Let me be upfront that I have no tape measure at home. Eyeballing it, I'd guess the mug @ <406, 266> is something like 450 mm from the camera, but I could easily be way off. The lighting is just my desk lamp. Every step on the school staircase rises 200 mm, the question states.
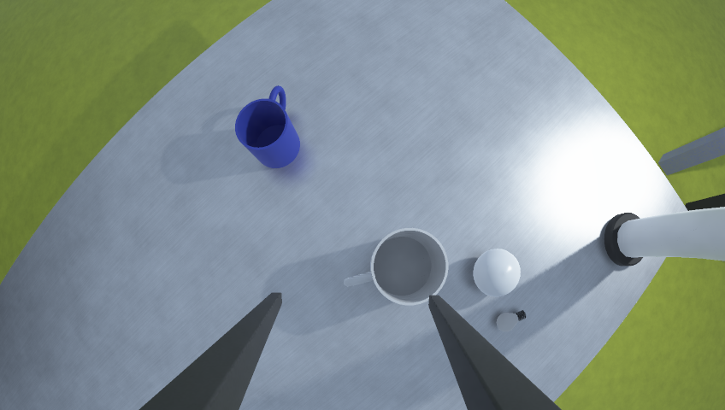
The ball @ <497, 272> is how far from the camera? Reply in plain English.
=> Seen from the camera, the ball @ <497, 272> lies at a depth of 454 mm.
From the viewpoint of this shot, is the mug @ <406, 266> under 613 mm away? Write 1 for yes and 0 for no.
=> 1
